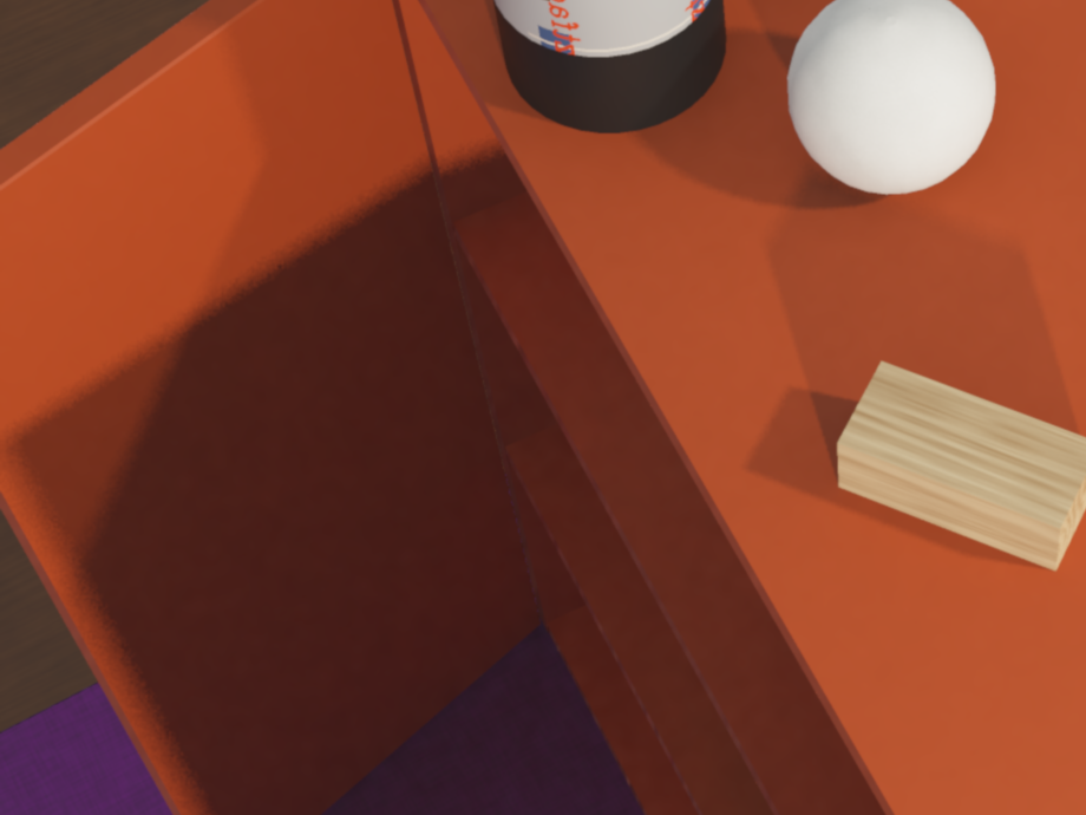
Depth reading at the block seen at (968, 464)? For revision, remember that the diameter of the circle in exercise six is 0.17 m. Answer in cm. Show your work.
Real size: about 4.0 cm
Edges: (942, 526), (991, 401)
Size in the image = sqrt((991 - 942)^2 + (526 - 401)^2) = 134 px
Focal length: about 2710 px
Depth = focal length * real size / size in the image = 2710 * 4.0 / 134 = 80.9 cm
